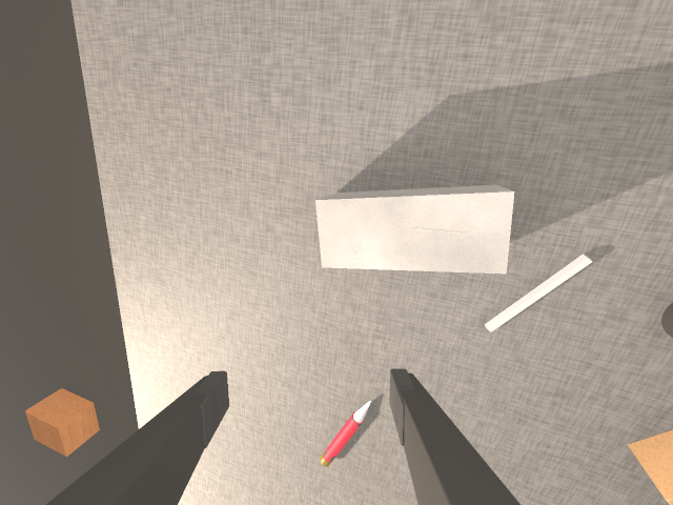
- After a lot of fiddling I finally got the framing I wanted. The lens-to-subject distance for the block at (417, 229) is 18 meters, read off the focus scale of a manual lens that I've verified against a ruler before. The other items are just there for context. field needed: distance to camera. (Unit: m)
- About 0.151 meters, going by the photo. Is 18 meters a typo?
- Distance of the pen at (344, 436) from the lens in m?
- ~0.252 meters
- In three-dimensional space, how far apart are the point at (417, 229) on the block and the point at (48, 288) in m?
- ~2.314 meters
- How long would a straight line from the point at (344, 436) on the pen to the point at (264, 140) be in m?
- ~0.252 meters
